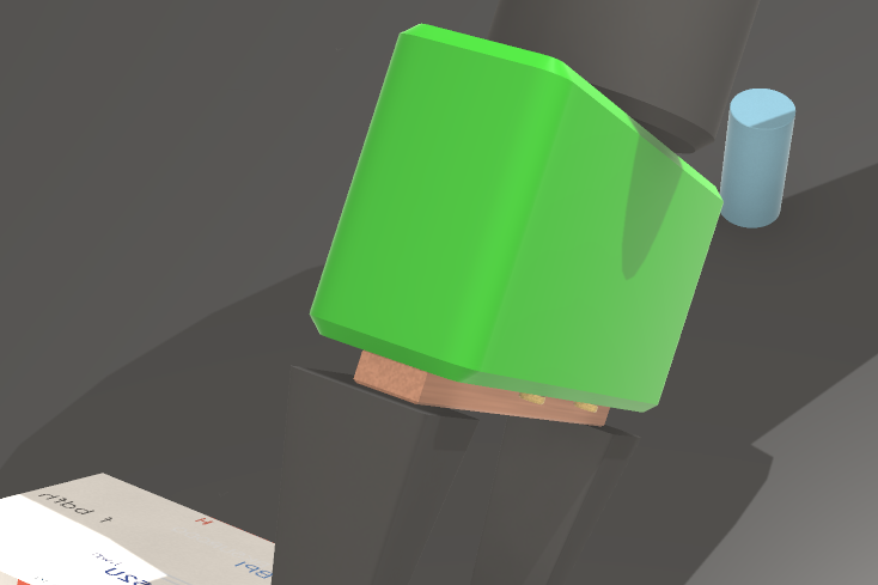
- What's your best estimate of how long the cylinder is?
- 5.8cm.
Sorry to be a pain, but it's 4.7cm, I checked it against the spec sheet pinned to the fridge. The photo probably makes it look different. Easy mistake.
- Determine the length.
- 4.7cm.
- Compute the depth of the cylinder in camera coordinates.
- 50.1cm.
